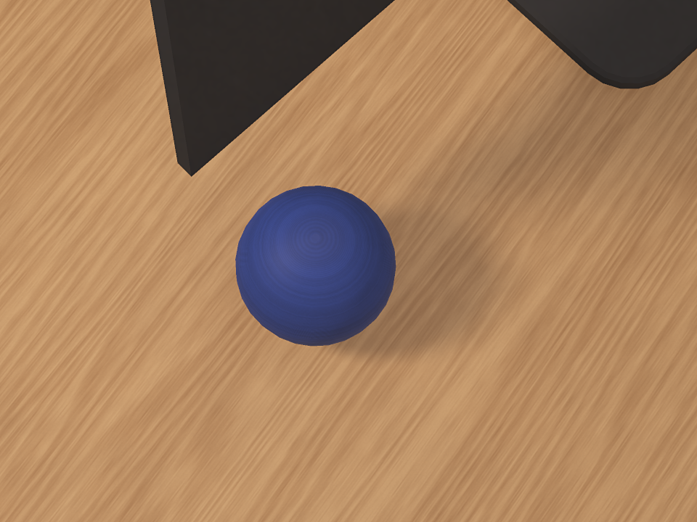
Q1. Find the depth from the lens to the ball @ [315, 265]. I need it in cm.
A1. 80.1 centimetres

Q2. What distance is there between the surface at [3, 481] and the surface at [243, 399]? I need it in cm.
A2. 10.5 centimetres

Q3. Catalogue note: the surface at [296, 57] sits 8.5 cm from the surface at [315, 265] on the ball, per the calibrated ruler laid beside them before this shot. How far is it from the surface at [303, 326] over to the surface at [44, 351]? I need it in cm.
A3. 12 centimetres

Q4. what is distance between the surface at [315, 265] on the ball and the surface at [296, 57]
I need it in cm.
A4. 8.5 centimetres

